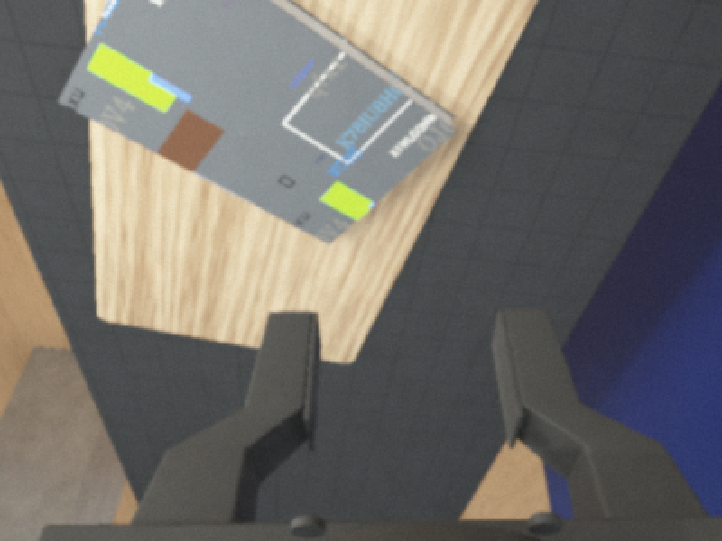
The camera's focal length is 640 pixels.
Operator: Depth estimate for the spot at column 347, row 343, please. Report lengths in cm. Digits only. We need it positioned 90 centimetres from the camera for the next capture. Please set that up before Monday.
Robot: 66.6
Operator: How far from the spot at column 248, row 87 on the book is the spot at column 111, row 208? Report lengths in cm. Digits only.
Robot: 18.9
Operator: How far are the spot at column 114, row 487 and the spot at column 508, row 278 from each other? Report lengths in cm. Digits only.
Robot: 202.5
